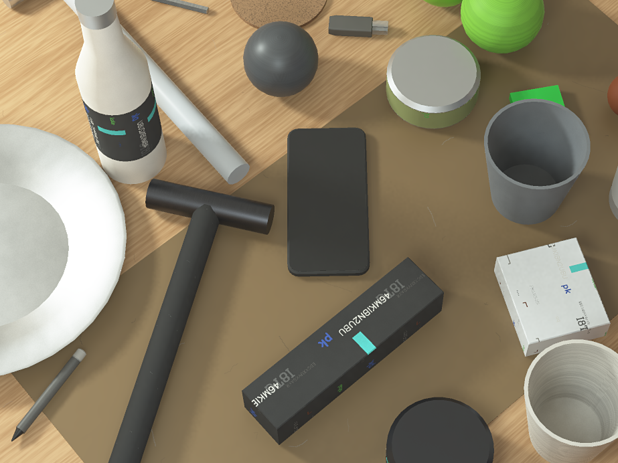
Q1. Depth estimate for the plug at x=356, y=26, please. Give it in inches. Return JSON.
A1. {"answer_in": 53.7}

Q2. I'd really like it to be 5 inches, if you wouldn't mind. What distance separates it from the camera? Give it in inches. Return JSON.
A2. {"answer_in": 53.7}

